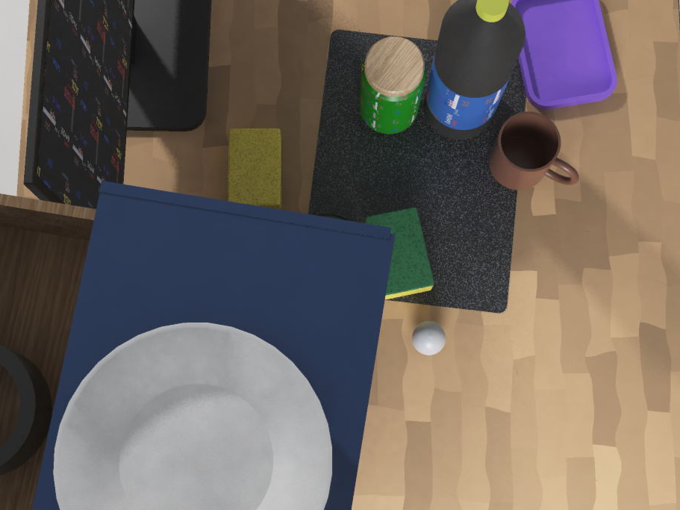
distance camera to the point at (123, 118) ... 128 centimeters
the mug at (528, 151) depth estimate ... 138 centimeters
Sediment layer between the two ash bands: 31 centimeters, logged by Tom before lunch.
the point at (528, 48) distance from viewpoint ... 141 centimeters
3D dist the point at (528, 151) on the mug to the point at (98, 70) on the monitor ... 54 centimeters
